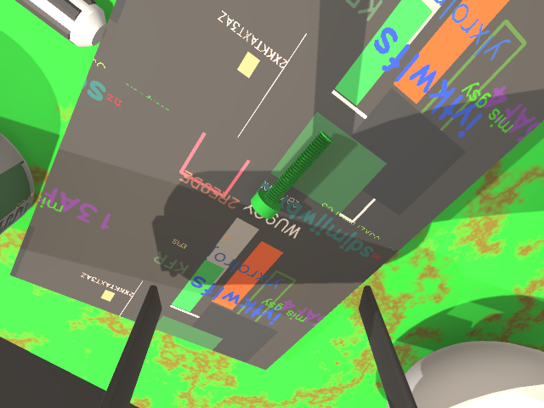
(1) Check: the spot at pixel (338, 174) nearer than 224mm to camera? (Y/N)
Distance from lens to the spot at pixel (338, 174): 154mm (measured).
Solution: Y
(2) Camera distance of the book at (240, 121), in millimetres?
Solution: 139mm
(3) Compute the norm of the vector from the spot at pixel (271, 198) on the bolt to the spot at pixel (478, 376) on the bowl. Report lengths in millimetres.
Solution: 171mm
